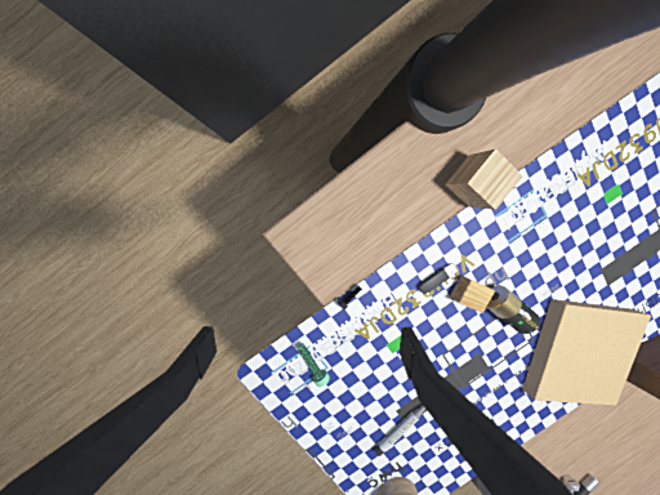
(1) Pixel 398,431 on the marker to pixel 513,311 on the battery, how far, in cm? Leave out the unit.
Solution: 21.3
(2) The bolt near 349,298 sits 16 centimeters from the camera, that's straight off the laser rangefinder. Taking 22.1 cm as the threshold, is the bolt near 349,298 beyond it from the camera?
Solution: no
